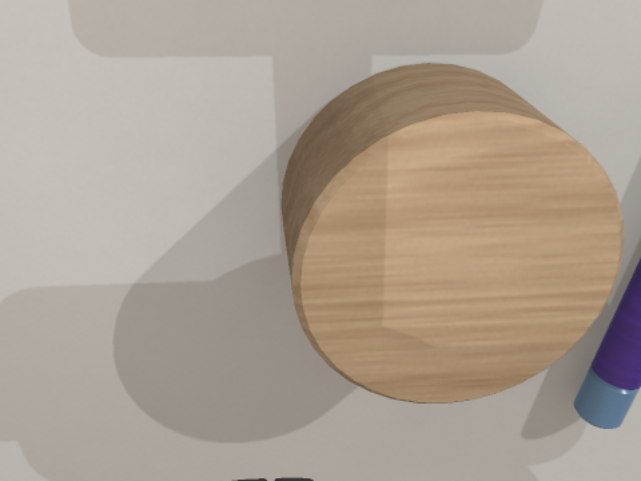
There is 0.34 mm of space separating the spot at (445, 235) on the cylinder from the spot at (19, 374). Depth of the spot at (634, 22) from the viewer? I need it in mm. 111 mm
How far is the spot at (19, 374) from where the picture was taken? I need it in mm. 129 mm
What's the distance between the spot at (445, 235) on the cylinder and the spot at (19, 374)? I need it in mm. It looks closer to 84 mm, so I'd double-check that 0.34 mm.
